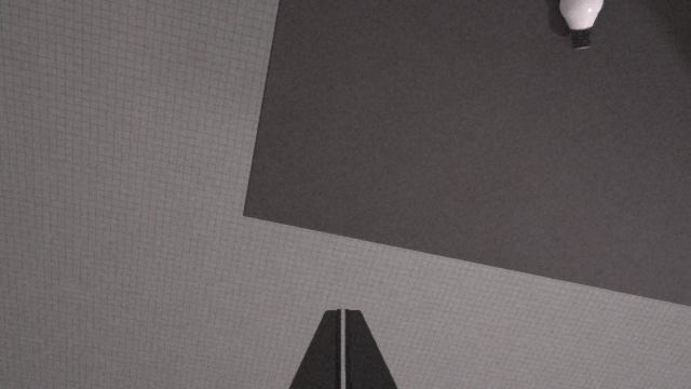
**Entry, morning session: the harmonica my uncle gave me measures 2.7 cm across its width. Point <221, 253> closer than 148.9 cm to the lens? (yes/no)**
Yes.

